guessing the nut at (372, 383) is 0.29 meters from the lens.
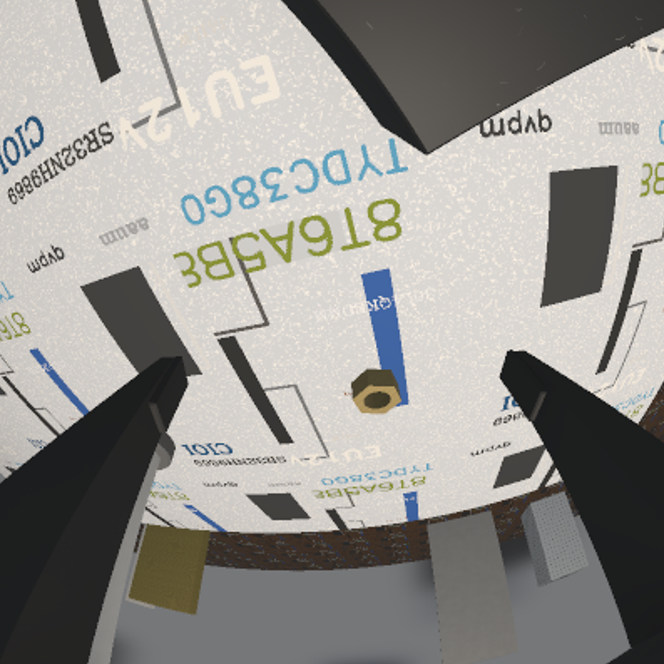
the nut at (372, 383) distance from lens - 0.241 meters
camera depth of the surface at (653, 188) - 0.157 meters
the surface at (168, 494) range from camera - 0.423 meters
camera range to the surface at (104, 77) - 0.118 meters
